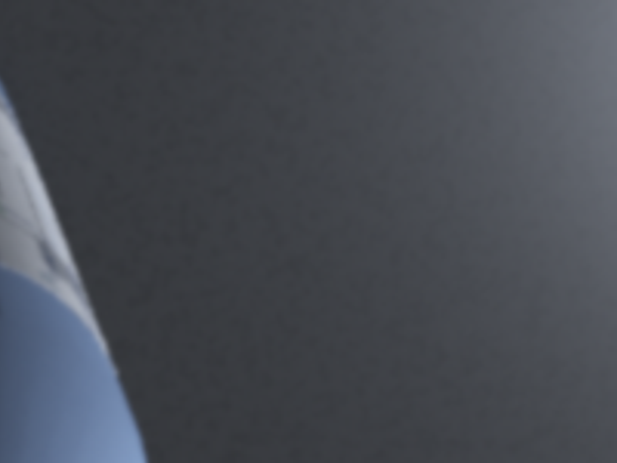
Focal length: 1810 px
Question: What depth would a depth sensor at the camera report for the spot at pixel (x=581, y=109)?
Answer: Relative to the camera, the spot at pixel (x=581, y=109) sits at a depth of 15.3 in.

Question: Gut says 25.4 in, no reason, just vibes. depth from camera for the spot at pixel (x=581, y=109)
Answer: The spot at pixel (x=581, y=109) is at a depth of 15.3 in.

